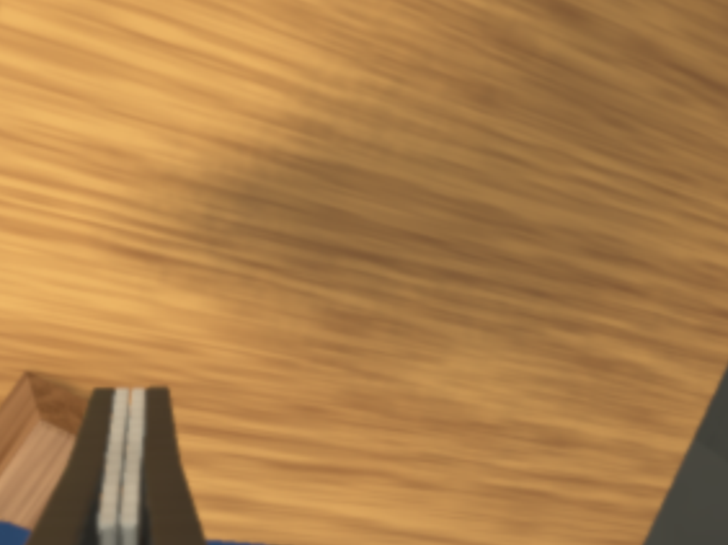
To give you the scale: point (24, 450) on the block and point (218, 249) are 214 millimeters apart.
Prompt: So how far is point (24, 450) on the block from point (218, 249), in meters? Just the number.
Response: 0.214

